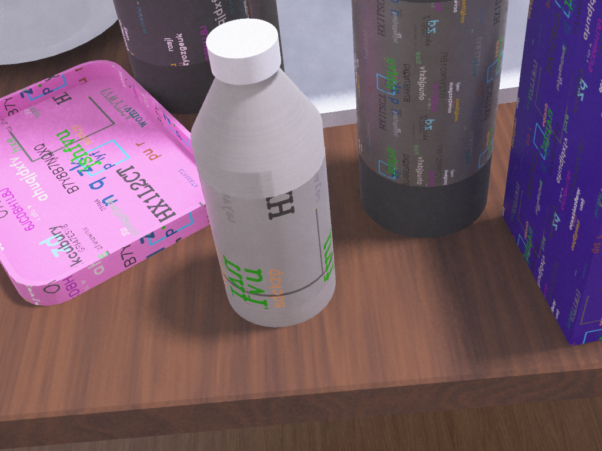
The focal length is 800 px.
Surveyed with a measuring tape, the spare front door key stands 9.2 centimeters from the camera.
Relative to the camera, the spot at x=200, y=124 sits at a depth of 35.5 centimeters.
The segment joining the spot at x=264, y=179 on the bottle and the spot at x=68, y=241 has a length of 18 centimeters.
